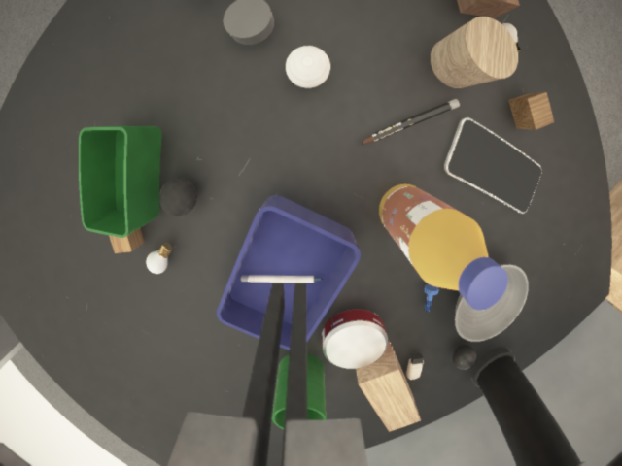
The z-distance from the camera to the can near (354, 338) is 32.4 cm.
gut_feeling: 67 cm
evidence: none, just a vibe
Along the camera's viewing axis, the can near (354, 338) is 32.4 cm out.
